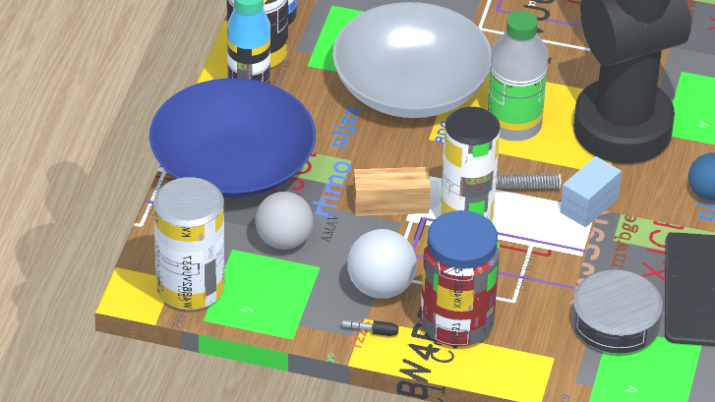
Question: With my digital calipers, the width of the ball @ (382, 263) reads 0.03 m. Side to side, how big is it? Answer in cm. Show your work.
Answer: Physical span: about 3.0 cm (your figure)
There's nothing to calculate: the width is 3.0 cm.
